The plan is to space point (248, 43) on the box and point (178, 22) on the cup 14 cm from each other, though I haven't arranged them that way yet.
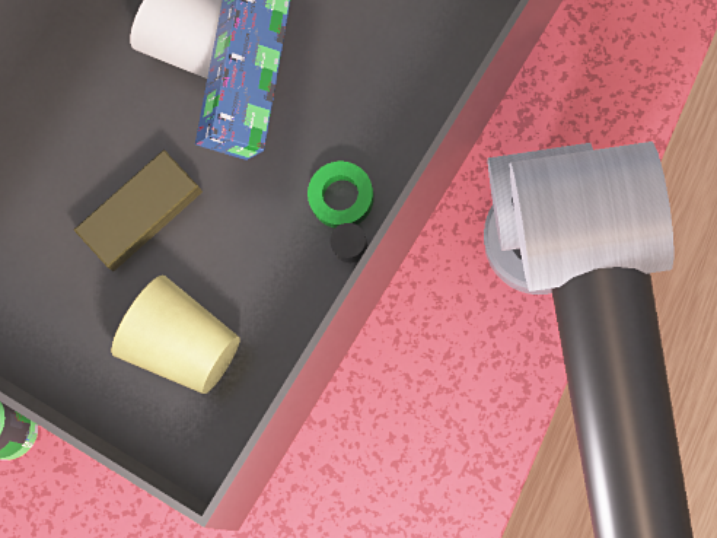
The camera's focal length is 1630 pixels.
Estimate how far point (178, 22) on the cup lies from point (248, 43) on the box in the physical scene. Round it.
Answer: Straight line: 8 cm.
